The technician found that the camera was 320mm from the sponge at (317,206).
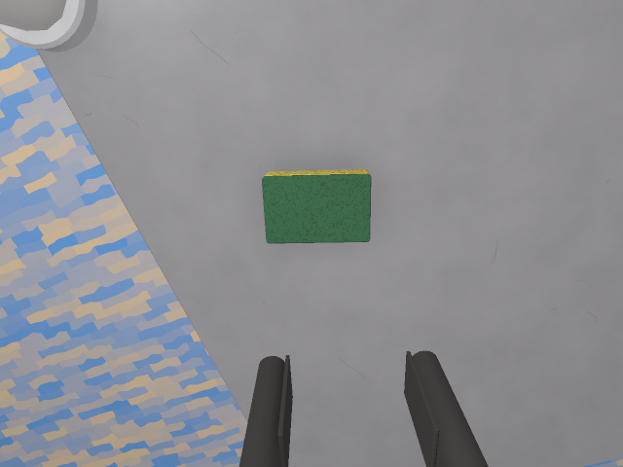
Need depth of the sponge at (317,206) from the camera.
320mm
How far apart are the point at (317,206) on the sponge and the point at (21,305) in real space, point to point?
1402mm
